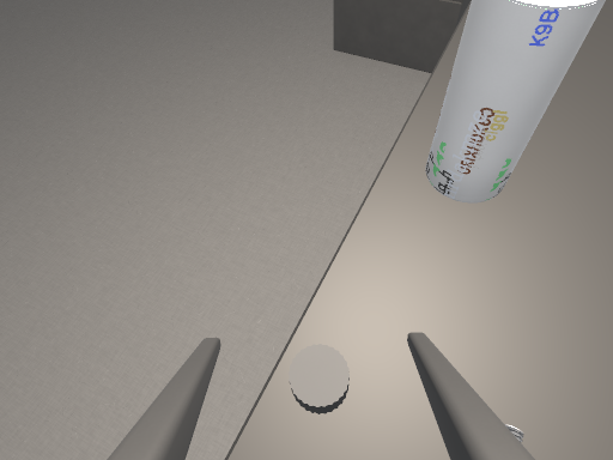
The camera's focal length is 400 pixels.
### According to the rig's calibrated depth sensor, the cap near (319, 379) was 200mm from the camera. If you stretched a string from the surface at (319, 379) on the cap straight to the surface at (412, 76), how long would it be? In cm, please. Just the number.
172.8

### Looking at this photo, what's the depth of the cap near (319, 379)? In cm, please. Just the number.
20

